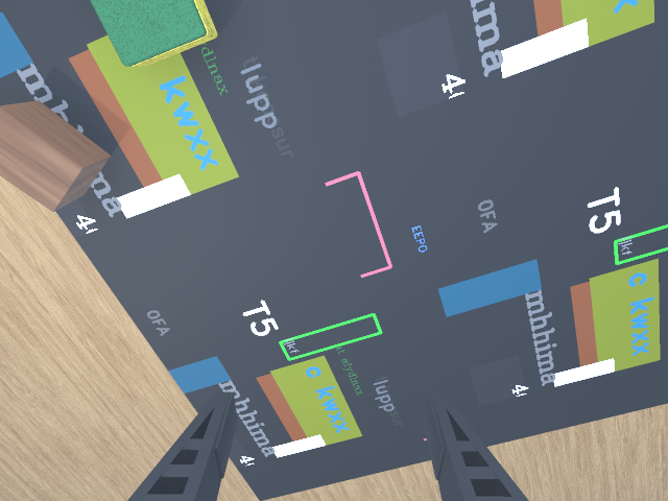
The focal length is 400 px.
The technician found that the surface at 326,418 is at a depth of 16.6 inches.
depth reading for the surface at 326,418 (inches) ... 16.6
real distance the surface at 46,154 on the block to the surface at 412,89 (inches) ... 9.9
